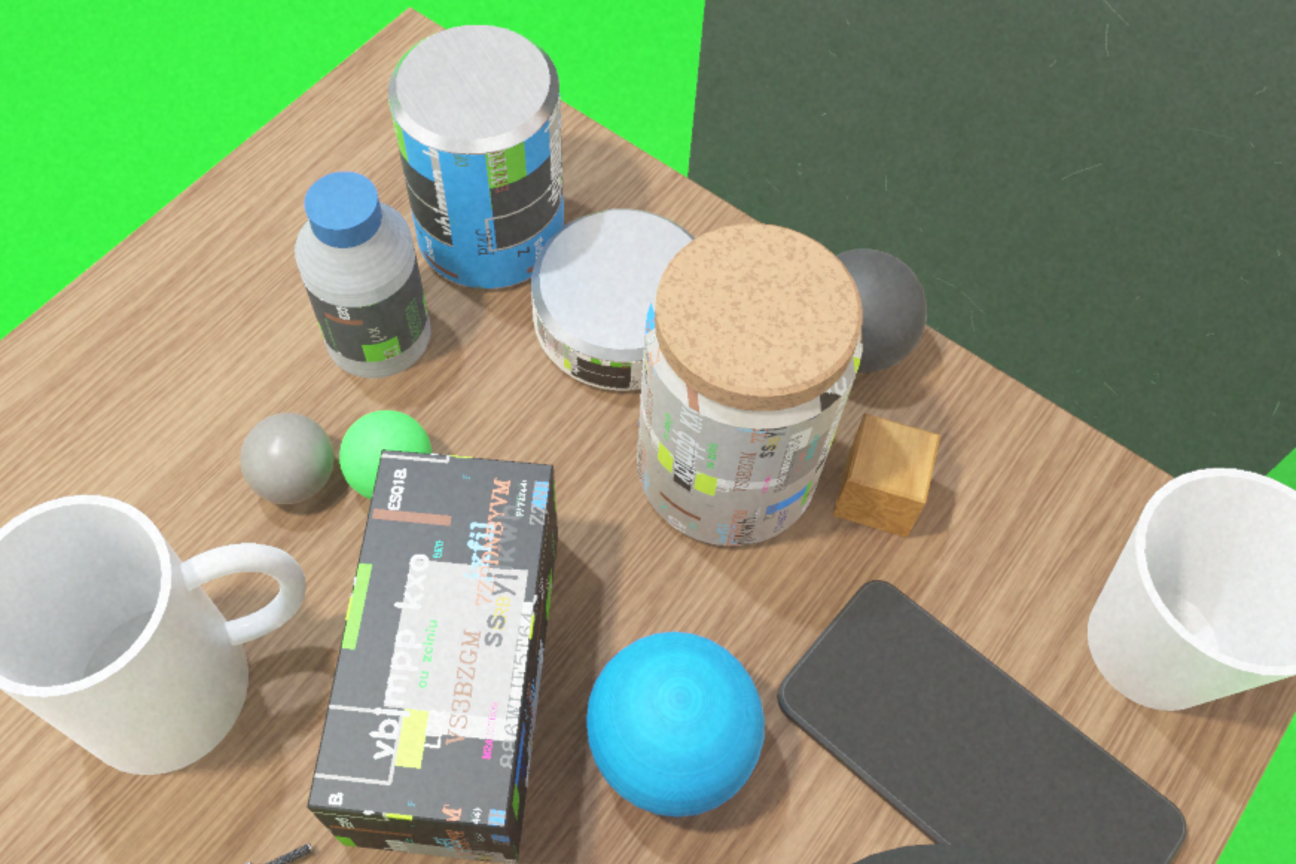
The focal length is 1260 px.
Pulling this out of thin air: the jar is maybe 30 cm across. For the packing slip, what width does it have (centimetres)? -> 7.5
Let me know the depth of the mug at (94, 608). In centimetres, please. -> 50.5
